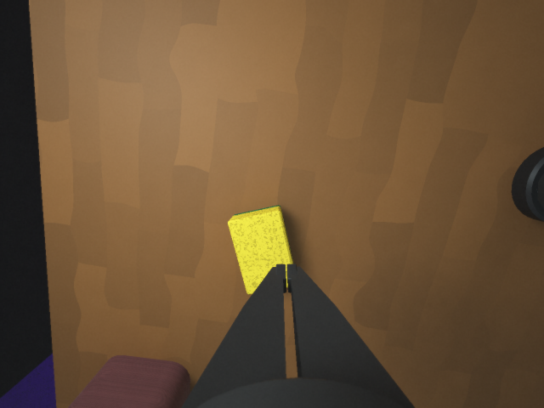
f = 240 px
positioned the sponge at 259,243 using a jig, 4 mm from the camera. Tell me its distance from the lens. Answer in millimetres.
That 4 mm doesn't fit this picture. I'd estimate 274 mm.
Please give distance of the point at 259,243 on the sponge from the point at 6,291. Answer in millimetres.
580 mm
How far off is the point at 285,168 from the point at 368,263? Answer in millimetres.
162 mm
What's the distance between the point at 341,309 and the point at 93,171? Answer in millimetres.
366 mm
